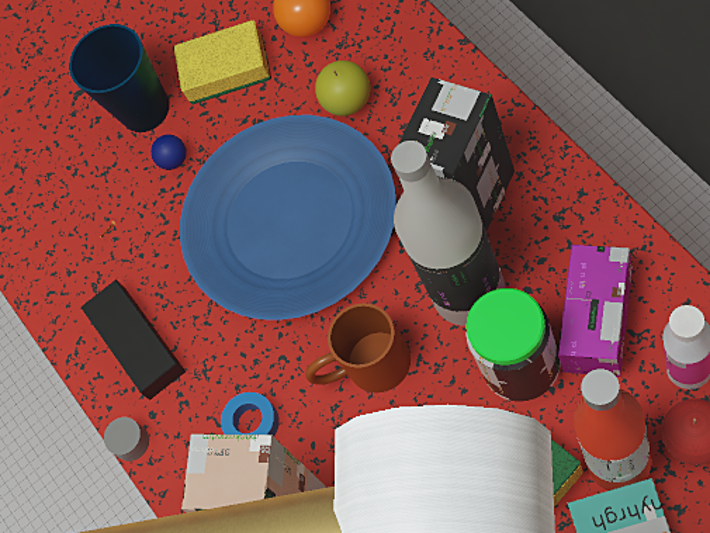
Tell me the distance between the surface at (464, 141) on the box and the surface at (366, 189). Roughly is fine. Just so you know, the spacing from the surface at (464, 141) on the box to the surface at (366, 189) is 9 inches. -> 9 inches
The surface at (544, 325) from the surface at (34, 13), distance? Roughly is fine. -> 35 inches
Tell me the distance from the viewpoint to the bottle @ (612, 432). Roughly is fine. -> 50 inches
